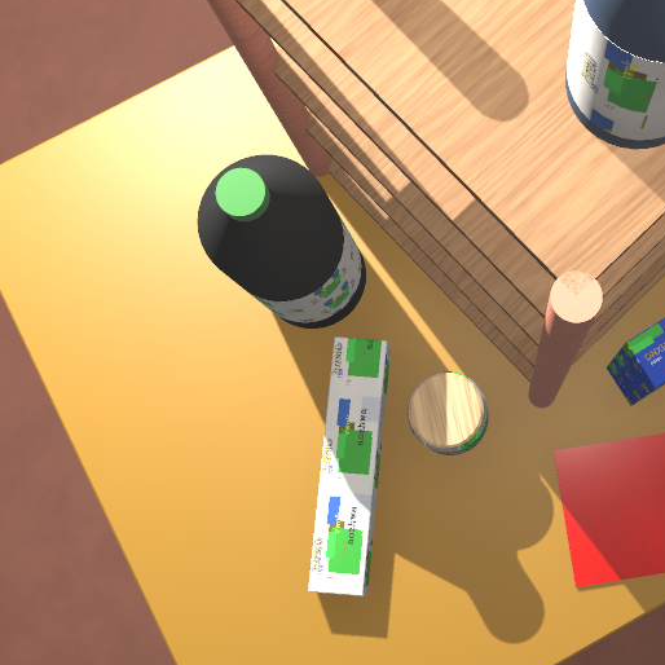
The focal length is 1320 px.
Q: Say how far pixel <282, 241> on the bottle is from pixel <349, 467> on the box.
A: roughly 0.262 metres
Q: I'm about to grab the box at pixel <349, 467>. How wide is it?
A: roughly 0.046 metres
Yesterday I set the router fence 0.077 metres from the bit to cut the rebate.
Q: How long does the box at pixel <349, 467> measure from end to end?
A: roughly 0.195 metres
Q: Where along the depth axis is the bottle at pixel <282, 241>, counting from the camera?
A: roughly 0.839 metres
